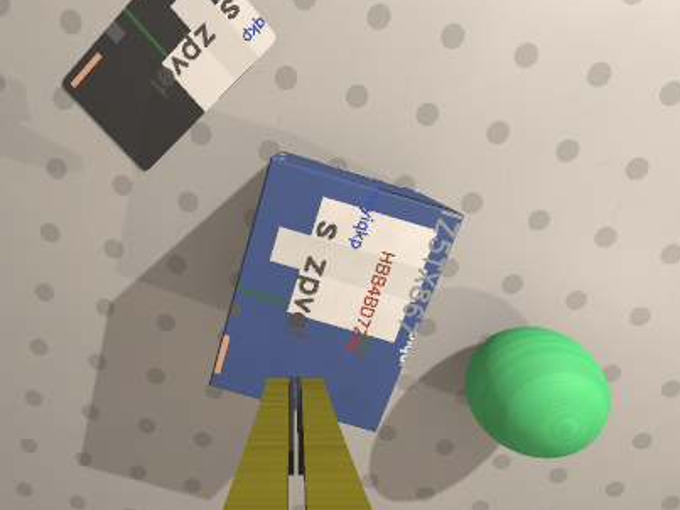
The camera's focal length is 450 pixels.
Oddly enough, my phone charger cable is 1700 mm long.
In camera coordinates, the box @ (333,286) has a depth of 152 mm.
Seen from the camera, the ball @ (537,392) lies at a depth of 188 mm.
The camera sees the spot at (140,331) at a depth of 224 mm.
